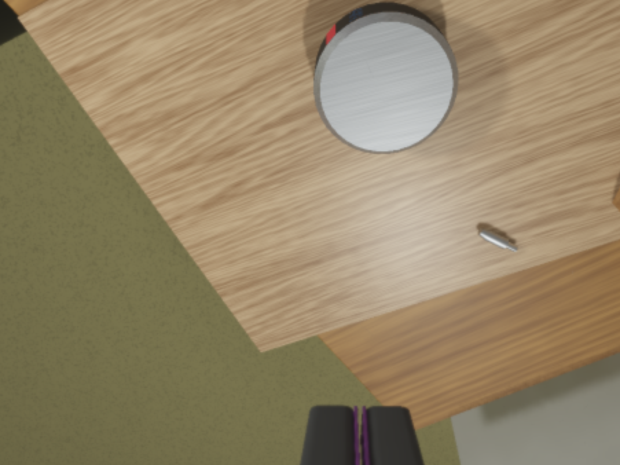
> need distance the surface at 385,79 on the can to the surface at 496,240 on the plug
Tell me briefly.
Somewhere around 16.3 centimetres.
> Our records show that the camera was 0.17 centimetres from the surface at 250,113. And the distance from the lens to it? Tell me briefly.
It looks closer to 36 centimetres, so I'd double-check that 0.17 centimetres.
